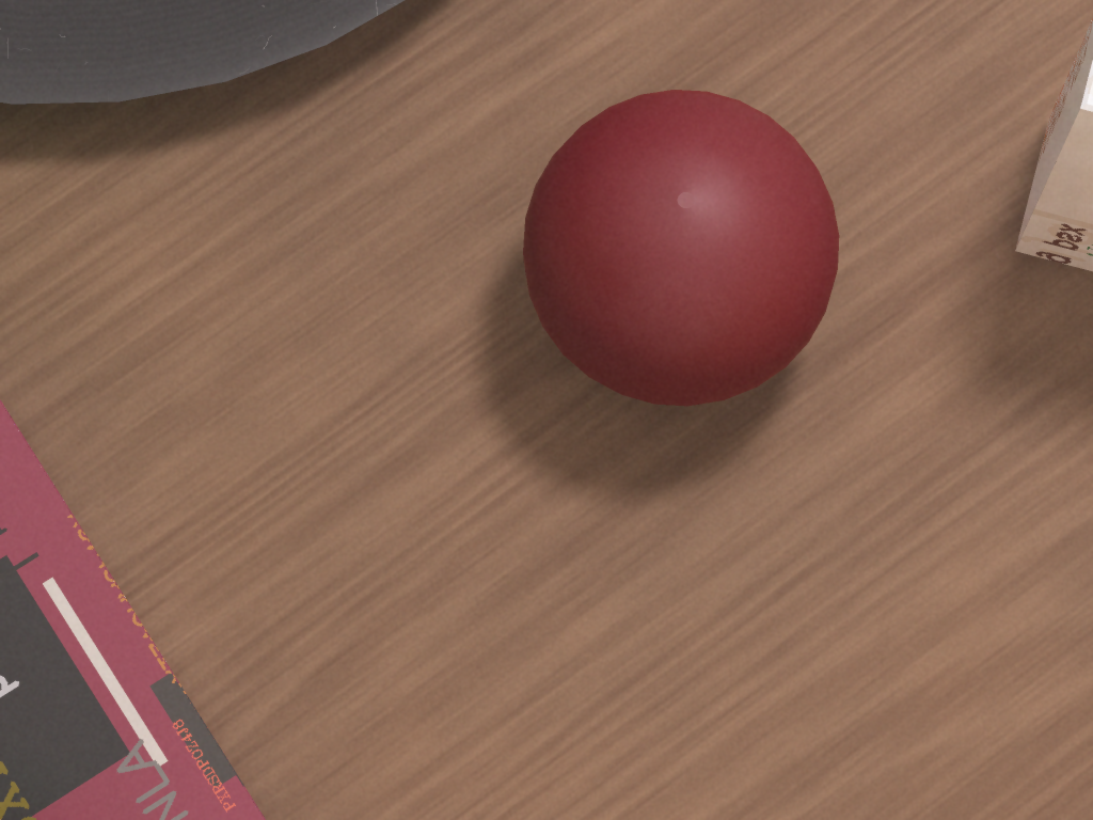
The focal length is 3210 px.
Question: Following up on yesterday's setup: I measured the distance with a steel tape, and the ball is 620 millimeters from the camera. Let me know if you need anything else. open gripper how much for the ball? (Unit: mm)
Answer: 63

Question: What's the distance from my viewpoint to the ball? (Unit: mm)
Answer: 620

